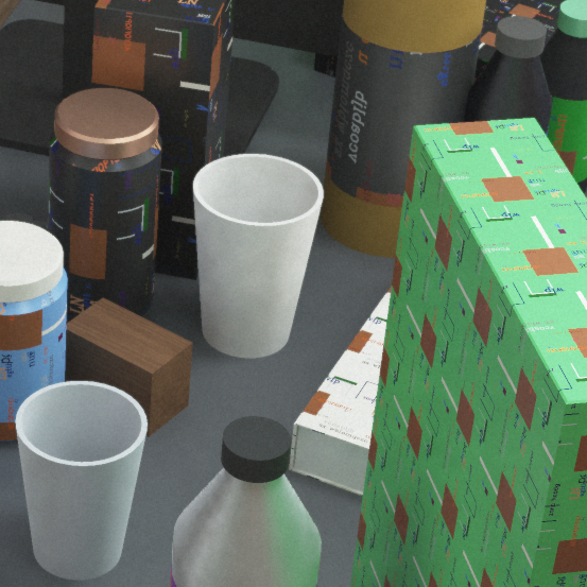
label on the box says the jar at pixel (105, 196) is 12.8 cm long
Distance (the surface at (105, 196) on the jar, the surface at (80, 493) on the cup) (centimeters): 22.8
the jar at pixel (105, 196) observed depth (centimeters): 123.7
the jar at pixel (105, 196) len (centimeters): 12.8
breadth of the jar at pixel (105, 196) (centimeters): 6.6
